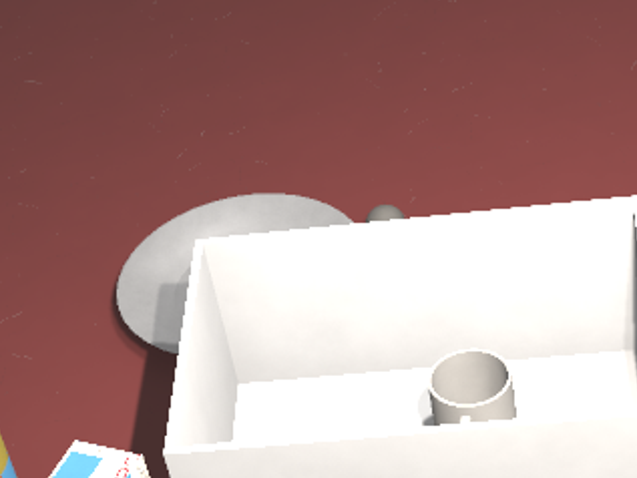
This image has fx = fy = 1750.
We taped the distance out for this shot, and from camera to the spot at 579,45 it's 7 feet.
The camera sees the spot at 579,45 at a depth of 7 feet.
